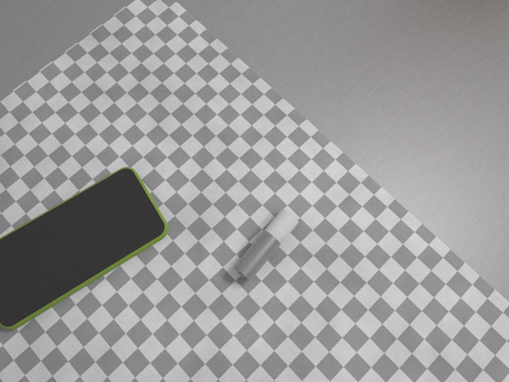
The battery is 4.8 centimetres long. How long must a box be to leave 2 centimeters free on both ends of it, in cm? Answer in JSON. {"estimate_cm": 8.8}
